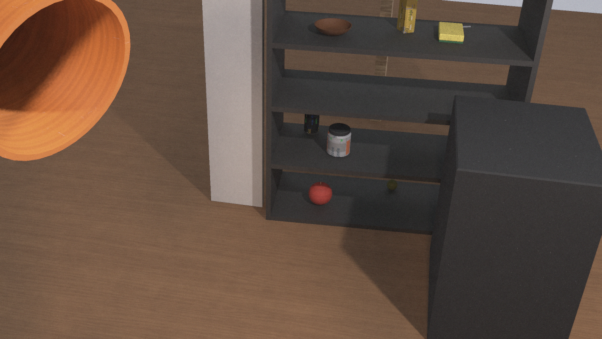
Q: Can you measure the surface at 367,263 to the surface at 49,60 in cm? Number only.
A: 195.2
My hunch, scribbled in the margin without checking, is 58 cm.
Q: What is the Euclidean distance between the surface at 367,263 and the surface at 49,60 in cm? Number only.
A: 195.2
